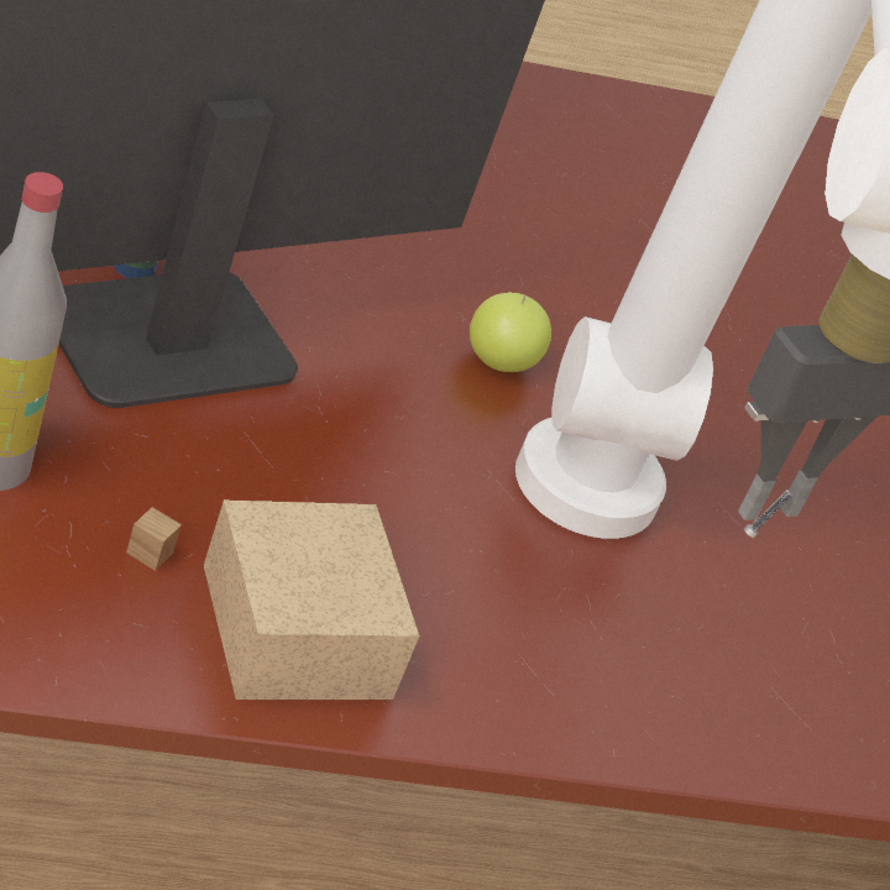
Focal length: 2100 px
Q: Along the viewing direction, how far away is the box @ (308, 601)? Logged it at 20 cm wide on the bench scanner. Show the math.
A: Real size: about 20.0 cm, as given
Opposite edges: (211, 600), (407, 600)
Size in pixels = 407 - 211 = 196 px
Distance = focal length * real size / size in pixels = 2100 * 20.0 / 196 = 214.3 cm
